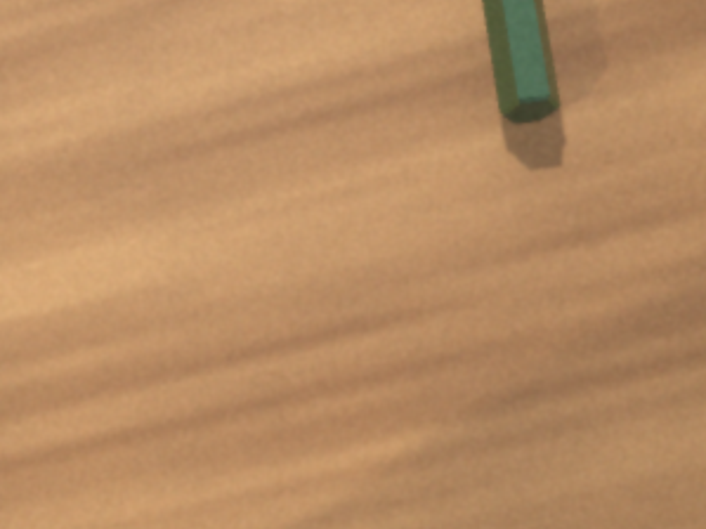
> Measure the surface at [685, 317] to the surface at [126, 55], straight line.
roughly 6.7 cm
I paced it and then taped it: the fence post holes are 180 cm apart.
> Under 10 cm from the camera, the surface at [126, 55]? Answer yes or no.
No
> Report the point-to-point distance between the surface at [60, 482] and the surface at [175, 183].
I'd say 3.5 cm.
